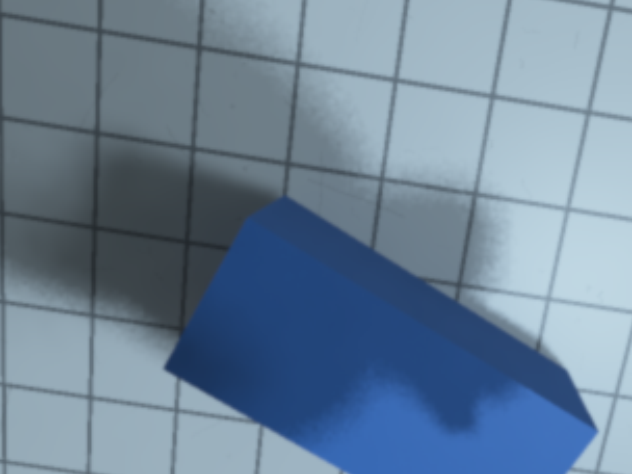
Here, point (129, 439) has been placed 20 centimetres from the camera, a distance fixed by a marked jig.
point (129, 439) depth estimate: 20 centimetres
